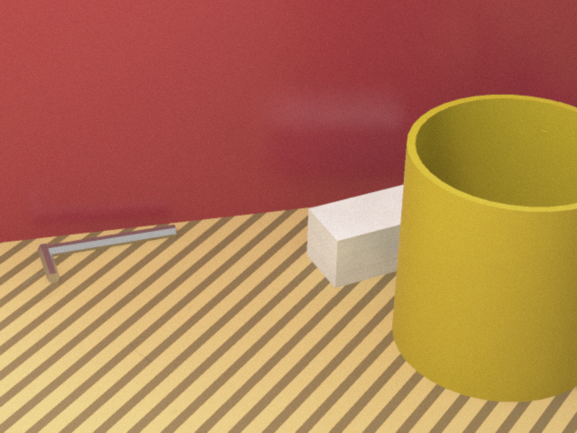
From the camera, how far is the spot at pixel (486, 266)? 50.4 centimeters
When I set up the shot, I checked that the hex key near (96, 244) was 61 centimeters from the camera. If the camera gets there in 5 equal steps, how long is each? 12.2 centimeters
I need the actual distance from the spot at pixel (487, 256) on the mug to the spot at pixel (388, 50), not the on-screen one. 13.7 centimeters
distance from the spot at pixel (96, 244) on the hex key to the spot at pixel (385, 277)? 12.2 centimeters
